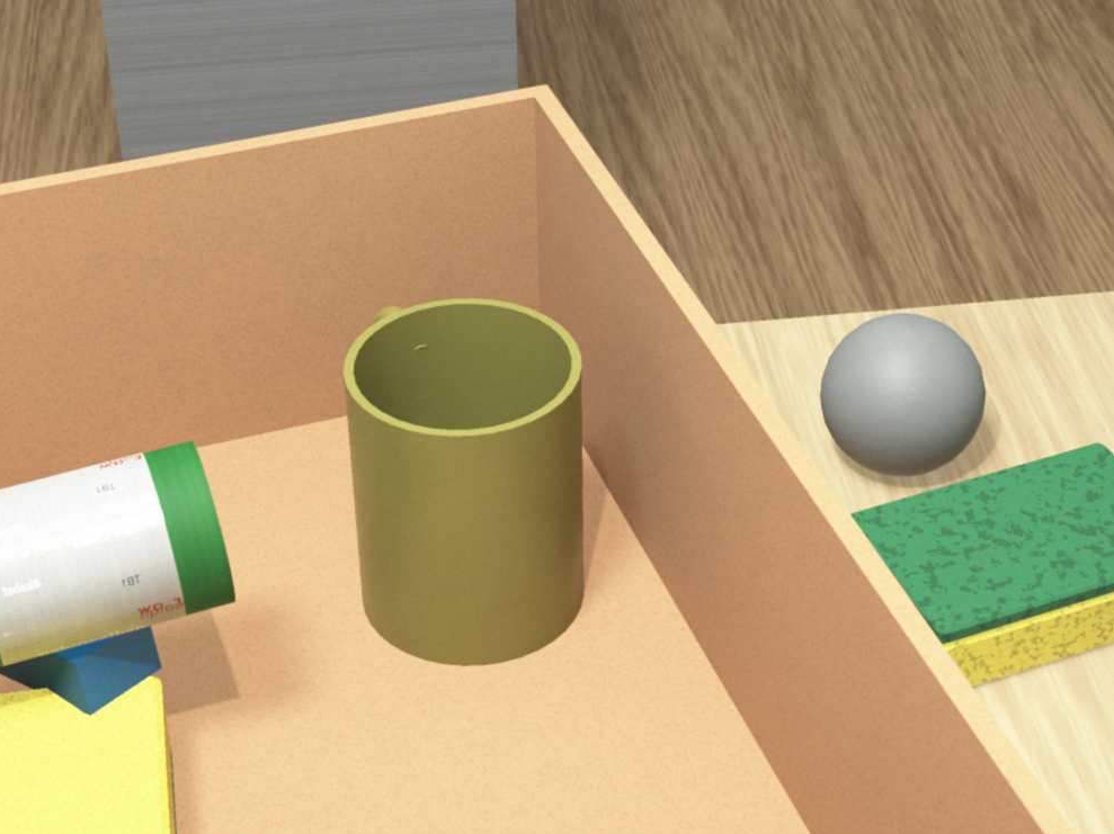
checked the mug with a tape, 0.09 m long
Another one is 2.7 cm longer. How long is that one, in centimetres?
11.7 cm
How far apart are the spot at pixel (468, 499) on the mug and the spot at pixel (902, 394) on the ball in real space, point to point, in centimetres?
Approximately 13 cm
